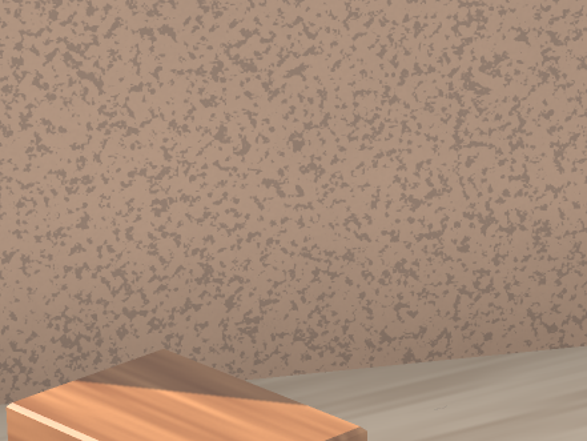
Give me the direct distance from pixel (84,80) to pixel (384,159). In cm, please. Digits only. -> 6.3
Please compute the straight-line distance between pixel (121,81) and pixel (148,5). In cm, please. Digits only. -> 1.6
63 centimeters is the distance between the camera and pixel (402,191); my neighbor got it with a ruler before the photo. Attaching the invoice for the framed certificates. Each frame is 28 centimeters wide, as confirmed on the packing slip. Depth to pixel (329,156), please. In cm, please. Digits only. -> 62.4
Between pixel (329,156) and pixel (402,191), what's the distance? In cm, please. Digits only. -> 1.7
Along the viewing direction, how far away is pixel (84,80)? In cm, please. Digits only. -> 60.8
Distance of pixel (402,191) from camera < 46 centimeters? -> No
